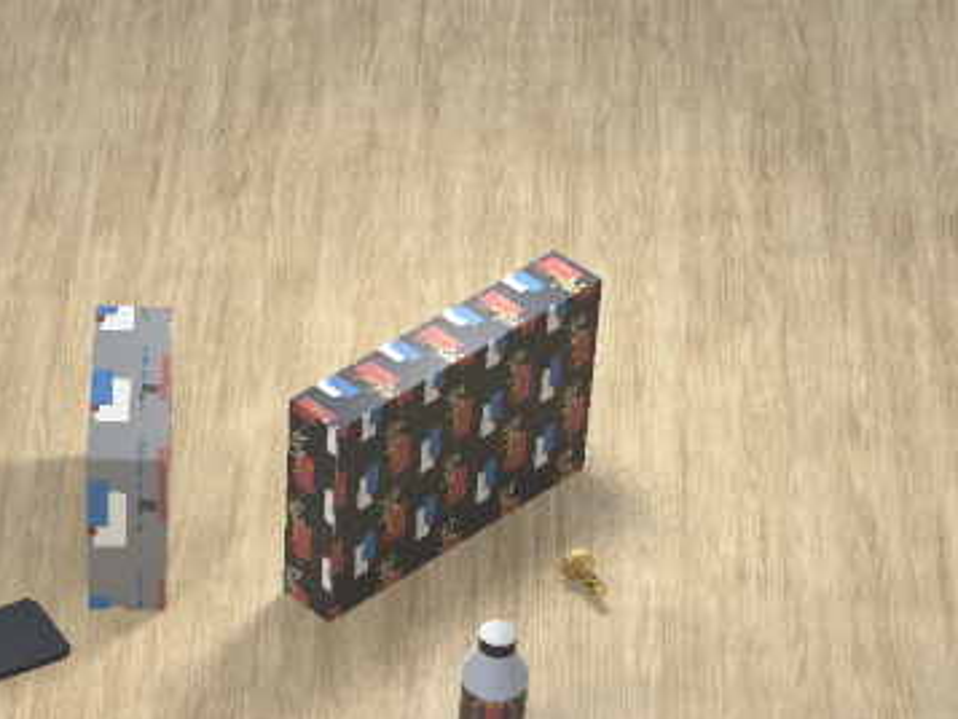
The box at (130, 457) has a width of 0.07 m.
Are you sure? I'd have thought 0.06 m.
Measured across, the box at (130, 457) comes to 0.07 m.
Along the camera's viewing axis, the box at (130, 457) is 3.01 m out.
